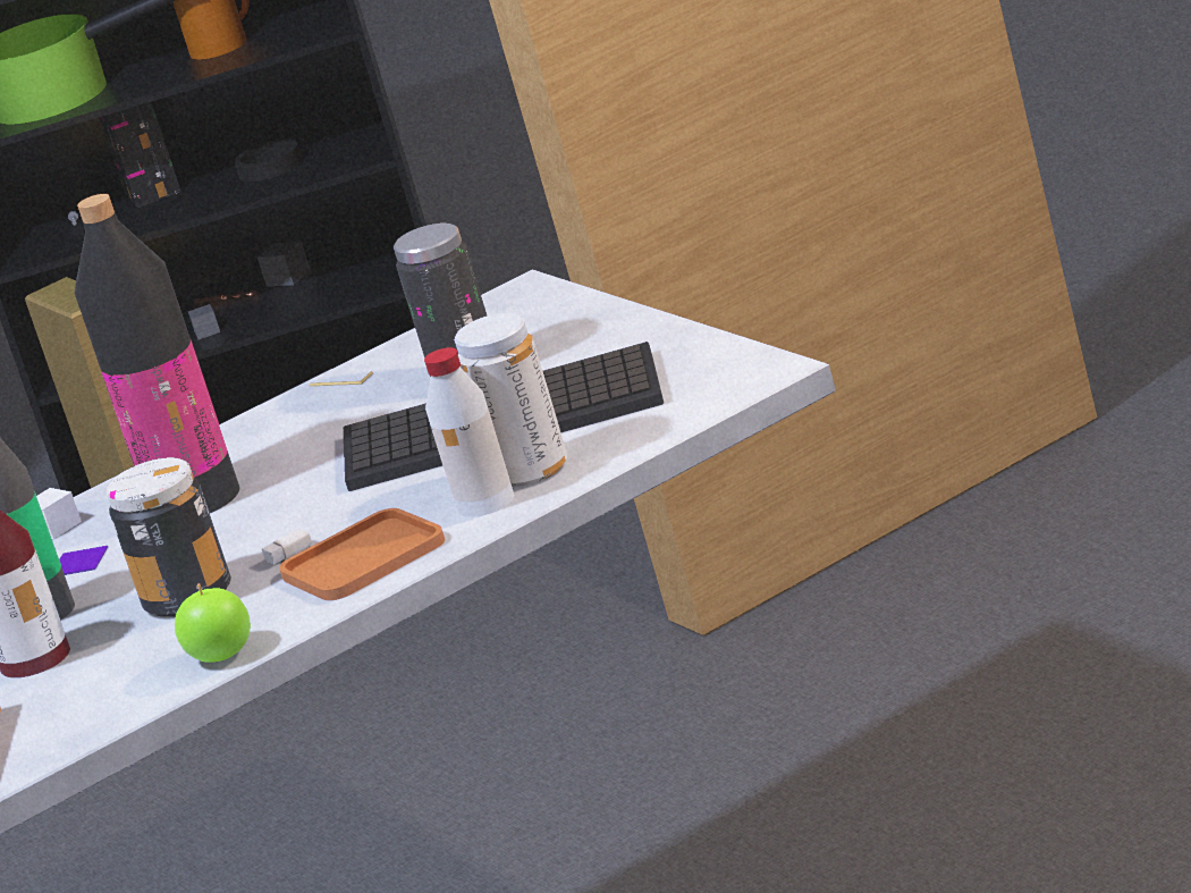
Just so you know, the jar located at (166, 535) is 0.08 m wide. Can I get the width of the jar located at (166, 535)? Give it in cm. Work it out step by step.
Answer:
Real size = 8.0 cm (as stated)
So the width is 8.0 cm.
